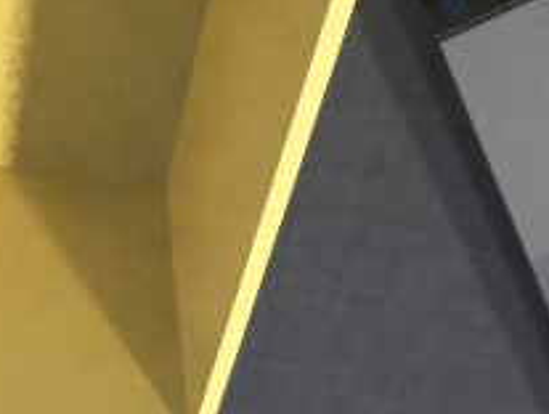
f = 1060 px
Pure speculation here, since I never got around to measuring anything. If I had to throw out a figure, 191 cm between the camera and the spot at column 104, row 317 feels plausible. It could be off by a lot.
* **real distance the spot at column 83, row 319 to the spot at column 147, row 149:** 5 cm.
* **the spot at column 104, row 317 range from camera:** 21 cm.
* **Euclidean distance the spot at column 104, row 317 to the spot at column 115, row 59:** 6 cm.
